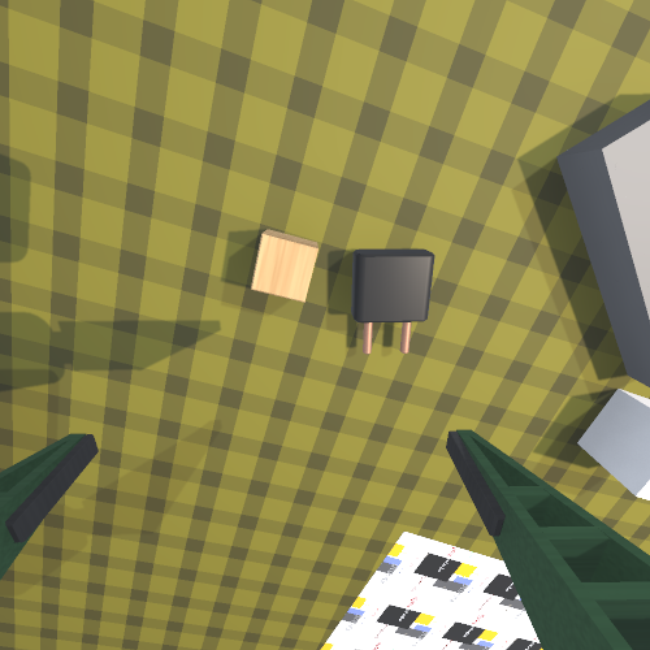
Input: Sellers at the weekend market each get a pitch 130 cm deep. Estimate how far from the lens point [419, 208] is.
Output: Its depth is about 16.1 cm.
